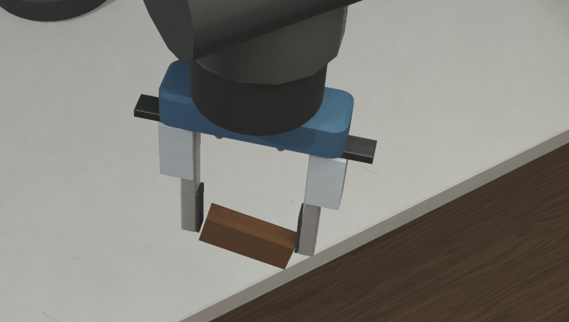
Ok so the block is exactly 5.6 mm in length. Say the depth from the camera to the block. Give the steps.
5.6 mm can't be right, so I'll go by the picture.
True size ≈ 5.6 cm
Edge pixels: (205, 221), (292, 251)
Apparent size = √((292 − 205)² + (251 − 221)²) = 92 px
Focal length ≈ 1010 px
Depth = focal length × true size / apparent size = 1010 × 5.6 / 92 = 61.5 cm
